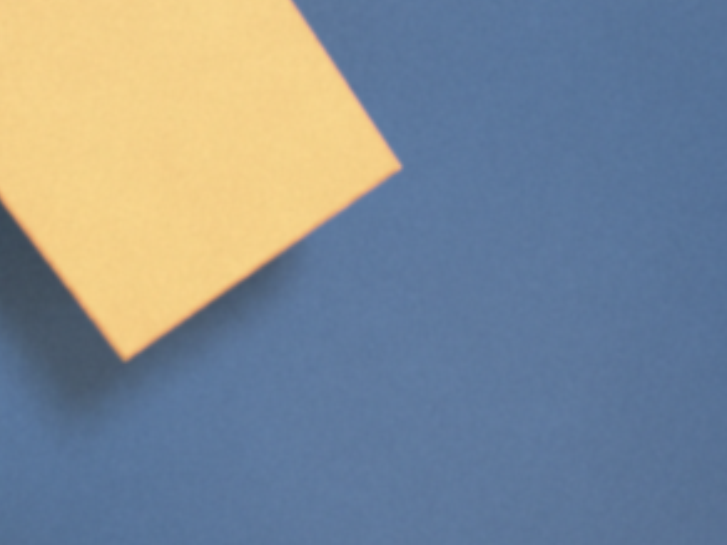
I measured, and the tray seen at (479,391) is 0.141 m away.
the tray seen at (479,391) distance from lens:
0.141 m.
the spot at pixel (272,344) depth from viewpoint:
0.132 m.
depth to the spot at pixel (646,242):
0.142 m.
